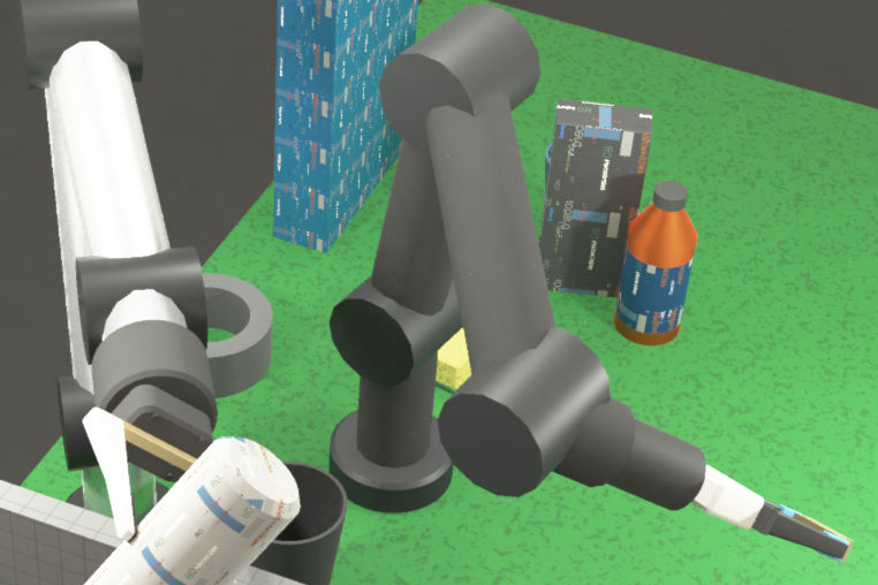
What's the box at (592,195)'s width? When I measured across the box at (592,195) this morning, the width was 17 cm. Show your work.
Actual span ≈ 17.0 cm (given)
So the width is 17.0 cm.
